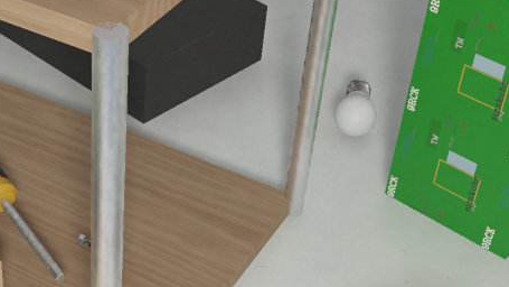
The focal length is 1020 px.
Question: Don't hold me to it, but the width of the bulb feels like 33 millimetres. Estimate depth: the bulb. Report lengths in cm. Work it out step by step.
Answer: True span: about 2.6 cm
Endpoints: (342, 99), (375, 119)
Span in the image = sqrt((375 - 342)^2 + (119 - 99)^2) = 39 px
Depth = focal length * true span / span in the image = 1020 * 2.6 / 39 = 68.0 cm
